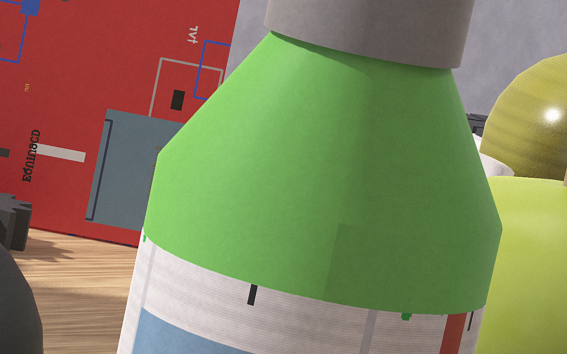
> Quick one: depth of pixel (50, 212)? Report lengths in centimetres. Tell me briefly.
Maybe 68.5 centimeters.
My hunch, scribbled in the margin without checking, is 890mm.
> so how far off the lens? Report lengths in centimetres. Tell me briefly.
Somewhere near 68.5 centimeters.
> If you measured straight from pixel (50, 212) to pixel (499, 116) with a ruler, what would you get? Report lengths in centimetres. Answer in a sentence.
That's roughly 17.2 centimeters.
